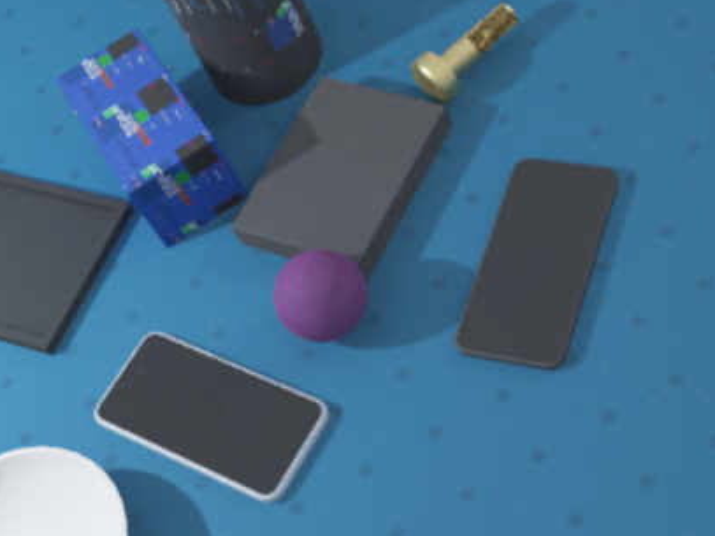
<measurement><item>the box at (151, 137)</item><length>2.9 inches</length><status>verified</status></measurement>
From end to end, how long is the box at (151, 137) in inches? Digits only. 2.9
